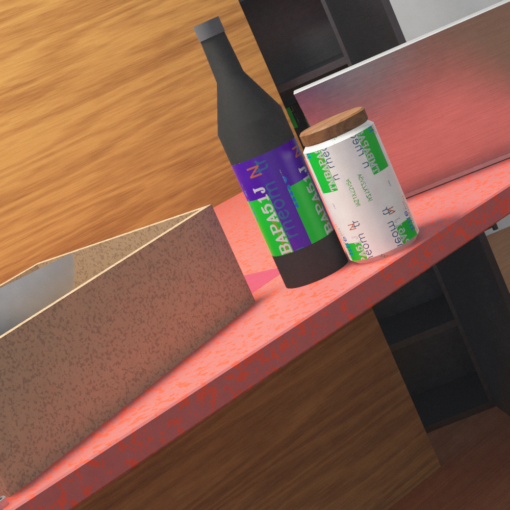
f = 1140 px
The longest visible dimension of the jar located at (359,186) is 15.8 centimetres.
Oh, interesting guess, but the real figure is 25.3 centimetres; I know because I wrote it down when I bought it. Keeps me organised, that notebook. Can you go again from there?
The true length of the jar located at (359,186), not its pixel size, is 25.3 centimetres.
